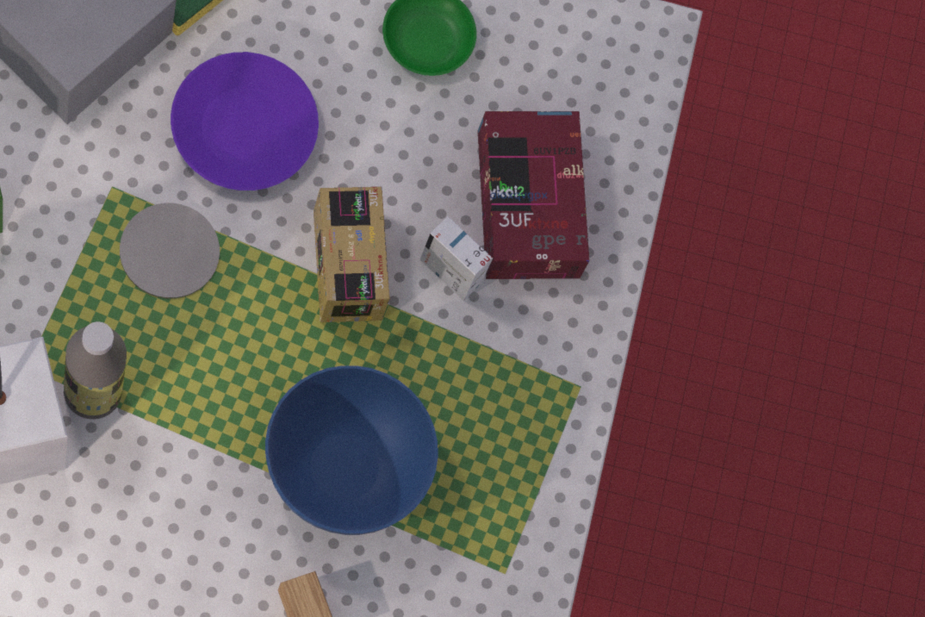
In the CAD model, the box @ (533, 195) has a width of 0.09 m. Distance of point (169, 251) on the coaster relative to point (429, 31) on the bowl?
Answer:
Straight line: 0.32 m.
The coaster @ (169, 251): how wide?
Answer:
0.09 m wide.
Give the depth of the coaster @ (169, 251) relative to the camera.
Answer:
That's 2.74 m.
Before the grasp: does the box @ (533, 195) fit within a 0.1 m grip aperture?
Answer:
yes
